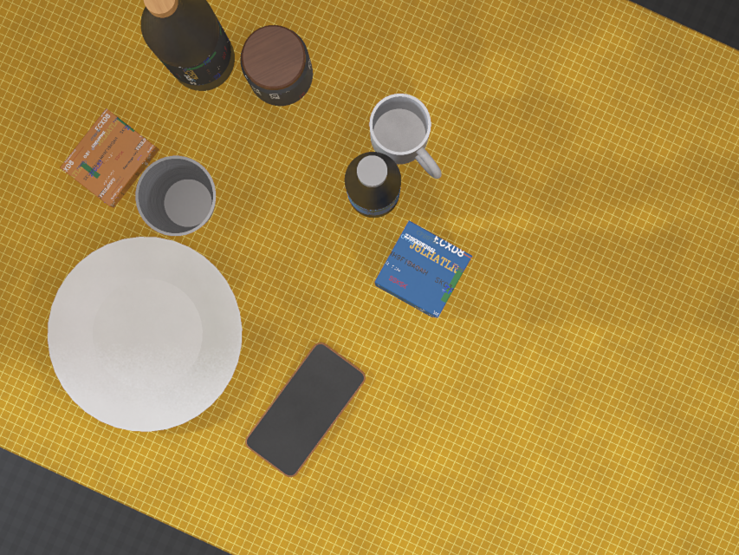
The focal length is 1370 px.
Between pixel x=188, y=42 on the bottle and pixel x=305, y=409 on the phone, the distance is 44cm.
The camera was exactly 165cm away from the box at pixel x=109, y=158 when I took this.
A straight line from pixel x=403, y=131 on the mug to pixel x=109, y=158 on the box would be 36cm long.
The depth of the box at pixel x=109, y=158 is 165cm.
